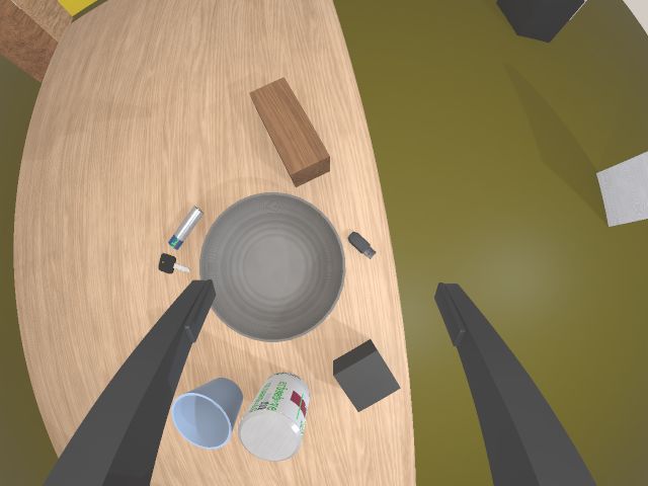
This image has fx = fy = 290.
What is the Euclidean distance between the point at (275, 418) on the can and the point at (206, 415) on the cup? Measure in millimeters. 160mm
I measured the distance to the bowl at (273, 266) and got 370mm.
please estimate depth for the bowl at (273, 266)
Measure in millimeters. 370mm
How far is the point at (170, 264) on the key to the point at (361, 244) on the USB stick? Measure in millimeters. 270mm
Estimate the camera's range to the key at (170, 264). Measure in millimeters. 374mm
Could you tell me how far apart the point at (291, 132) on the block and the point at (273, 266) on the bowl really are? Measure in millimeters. 173mm
